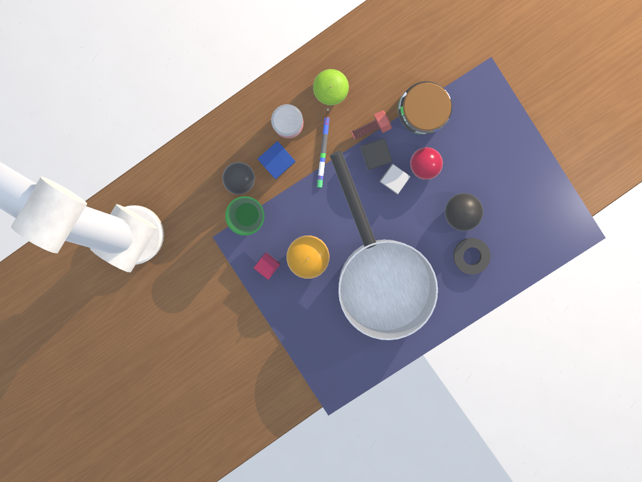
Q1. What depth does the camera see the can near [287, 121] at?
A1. 6.8 feet

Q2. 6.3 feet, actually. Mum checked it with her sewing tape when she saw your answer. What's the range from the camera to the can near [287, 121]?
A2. 6.3 feet

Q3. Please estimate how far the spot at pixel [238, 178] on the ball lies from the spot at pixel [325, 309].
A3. 0.9 feet

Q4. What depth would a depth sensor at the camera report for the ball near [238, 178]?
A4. 6.5 feet

